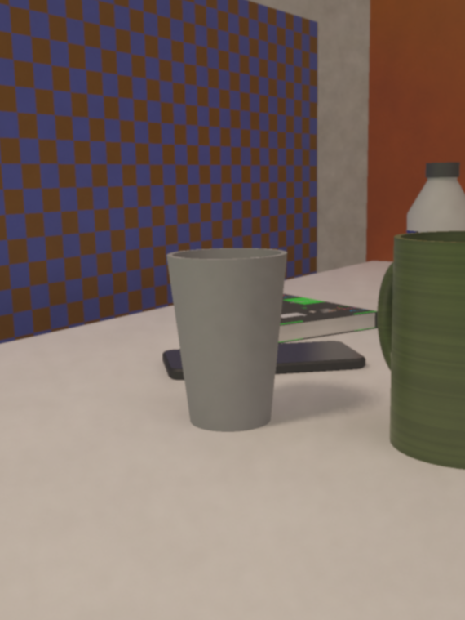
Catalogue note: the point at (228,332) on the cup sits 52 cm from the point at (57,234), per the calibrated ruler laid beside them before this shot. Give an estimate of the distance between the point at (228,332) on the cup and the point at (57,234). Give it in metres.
0.52

